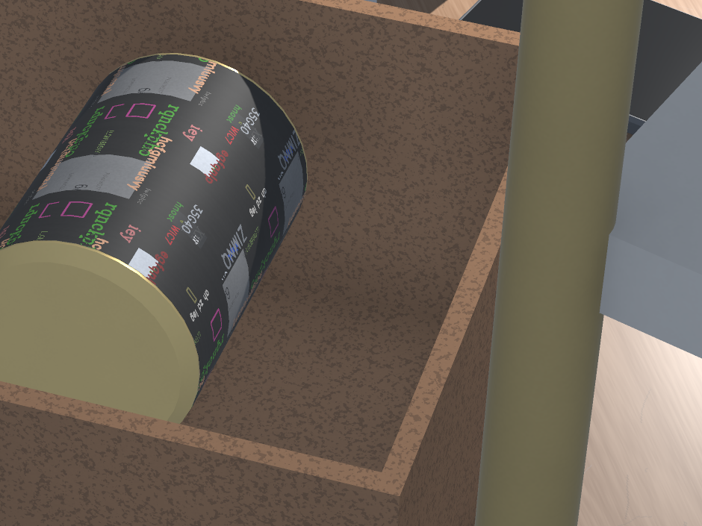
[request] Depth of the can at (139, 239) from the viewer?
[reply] 32 inches
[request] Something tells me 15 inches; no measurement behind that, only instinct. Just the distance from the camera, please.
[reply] 32 inches
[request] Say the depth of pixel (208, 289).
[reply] 32.5 inches
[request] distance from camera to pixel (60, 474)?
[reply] 30.1 inches
